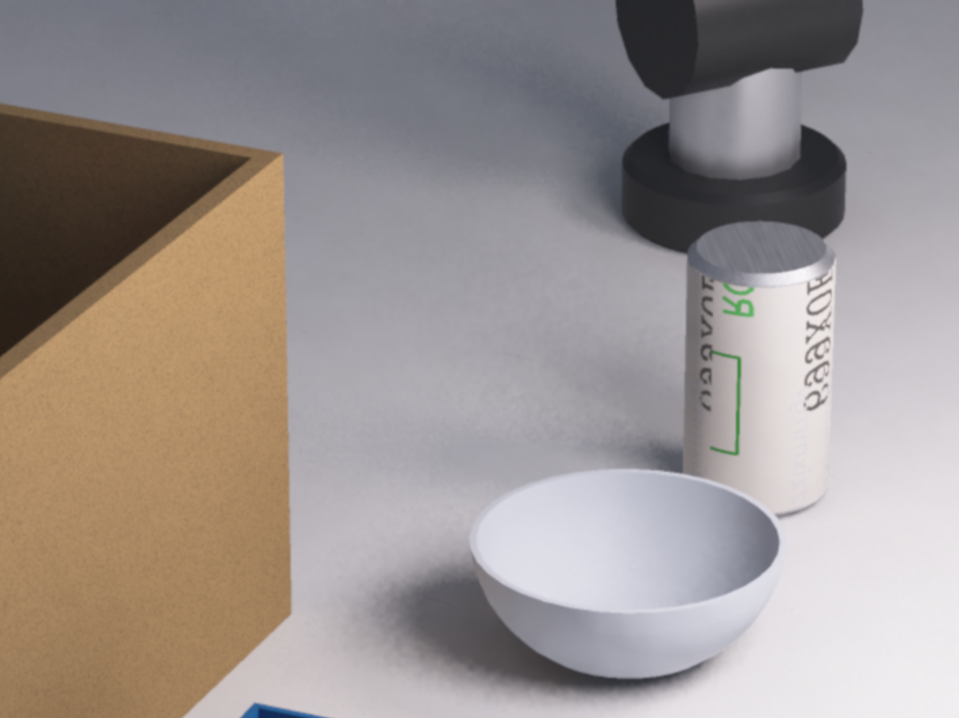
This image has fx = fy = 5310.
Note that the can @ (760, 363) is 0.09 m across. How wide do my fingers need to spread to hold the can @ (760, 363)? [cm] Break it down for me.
True size ≈ 9.0 cm (given)
There's nothing to calculate: the width is 9.0 cm.
